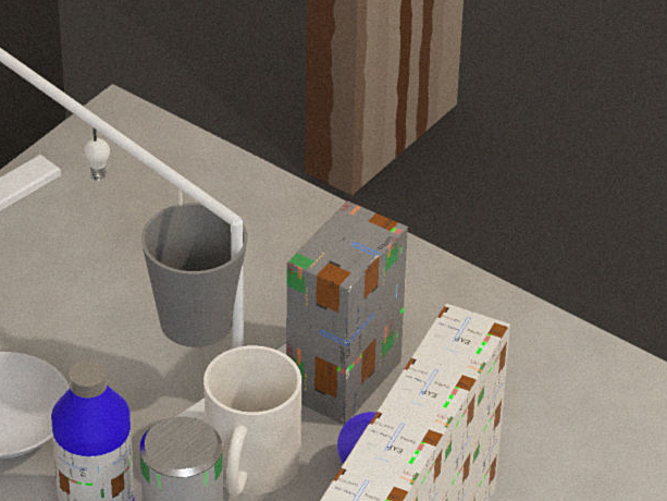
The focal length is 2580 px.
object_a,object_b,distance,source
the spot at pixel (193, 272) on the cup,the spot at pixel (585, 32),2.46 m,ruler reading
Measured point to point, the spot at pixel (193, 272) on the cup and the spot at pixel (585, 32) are 2.46 m apart.
